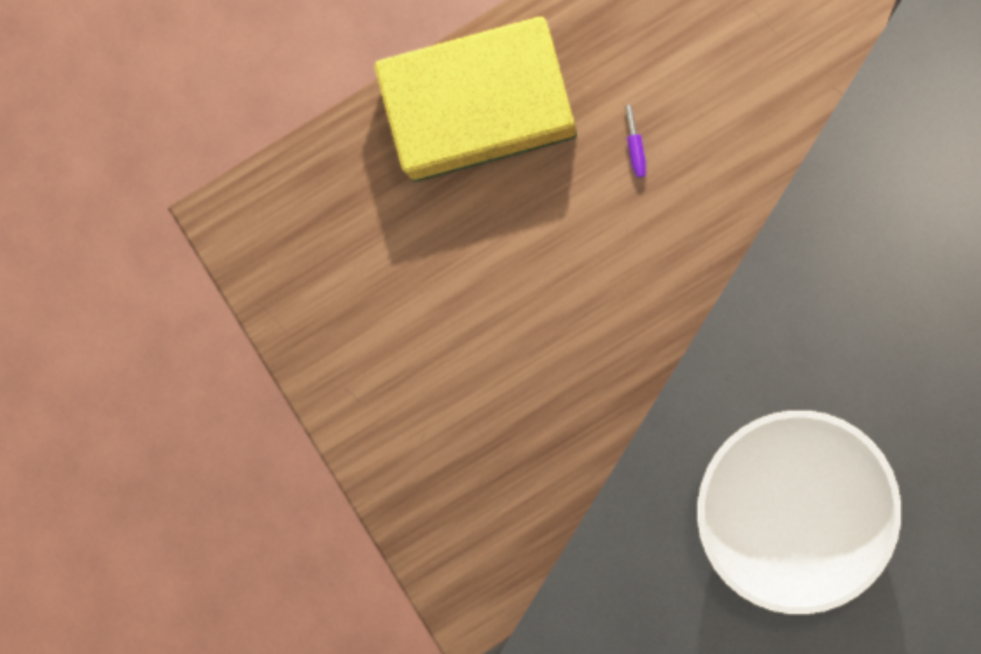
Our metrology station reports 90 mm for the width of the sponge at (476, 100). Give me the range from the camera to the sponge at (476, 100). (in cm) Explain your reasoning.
Physical span ~ 9.0 cm, as given
Opposite edges: (459, 39), (492, 160)
Span in pixels = sqrt((492 - 459)**2 + (160 - 39)**2) = 125 px
Focal length ~ 1780 px
Depth = focal length * physical span / span in pixels = 1780 * 9.0 / 125 = 128.2 cm
